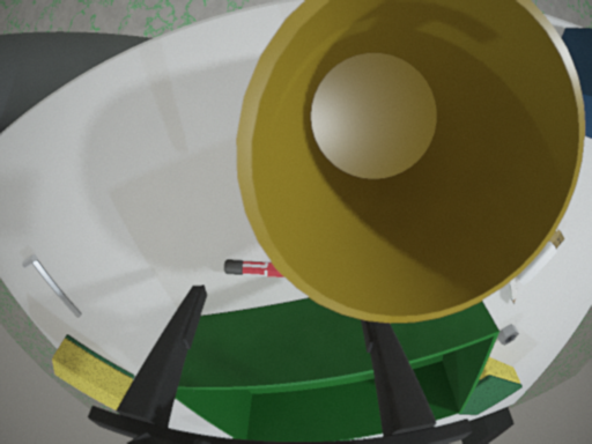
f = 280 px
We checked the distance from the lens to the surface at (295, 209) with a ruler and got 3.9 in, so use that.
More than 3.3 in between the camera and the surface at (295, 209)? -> Yes
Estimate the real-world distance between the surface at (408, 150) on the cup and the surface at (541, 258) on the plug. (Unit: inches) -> 7.1
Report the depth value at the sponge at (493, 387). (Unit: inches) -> 10.1
